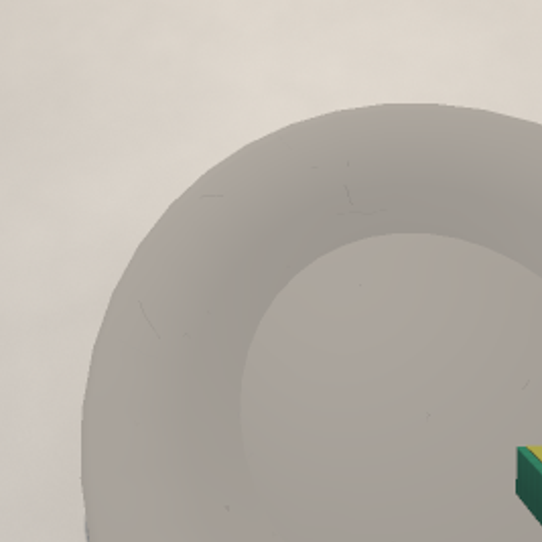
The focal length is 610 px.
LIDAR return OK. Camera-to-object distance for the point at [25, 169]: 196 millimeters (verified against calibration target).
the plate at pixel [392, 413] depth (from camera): 160 millimeters
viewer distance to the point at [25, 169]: 196 millimeters
